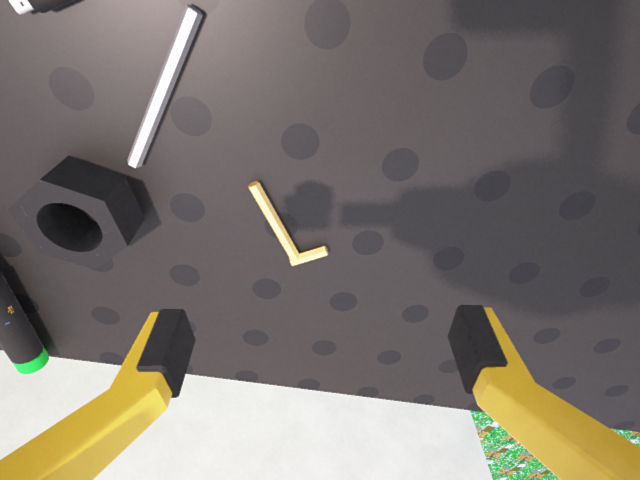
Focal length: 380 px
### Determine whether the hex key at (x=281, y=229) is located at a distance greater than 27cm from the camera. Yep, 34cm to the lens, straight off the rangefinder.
yes

